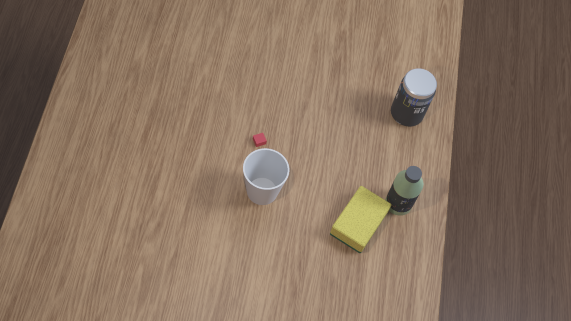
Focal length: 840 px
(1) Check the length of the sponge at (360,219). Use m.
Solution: 0.12m
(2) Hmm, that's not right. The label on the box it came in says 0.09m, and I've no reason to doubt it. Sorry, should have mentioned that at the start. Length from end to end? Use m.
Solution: 0.09m
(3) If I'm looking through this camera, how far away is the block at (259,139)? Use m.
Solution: 1.33m
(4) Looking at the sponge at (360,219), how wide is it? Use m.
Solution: 0.06m
